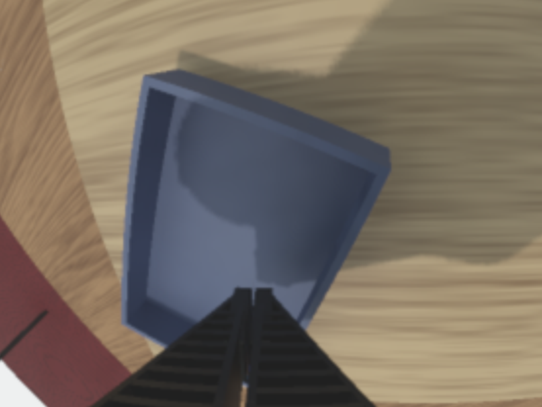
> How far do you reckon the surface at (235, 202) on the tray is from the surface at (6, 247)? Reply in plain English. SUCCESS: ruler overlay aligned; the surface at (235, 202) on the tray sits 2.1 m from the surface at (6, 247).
It comes to 2.1 m.
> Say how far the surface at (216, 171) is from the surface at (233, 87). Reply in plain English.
I get 0.029 m.
